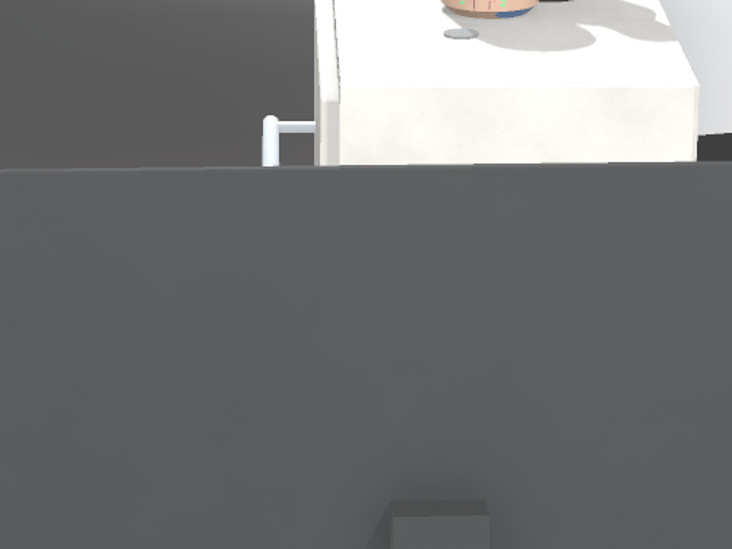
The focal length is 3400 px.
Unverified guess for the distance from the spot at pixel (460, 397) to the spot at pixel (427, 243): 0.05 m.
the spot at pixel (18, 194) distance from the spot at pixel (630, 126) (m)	0.39
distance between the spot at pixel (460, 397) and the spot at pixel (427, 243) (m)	0.1
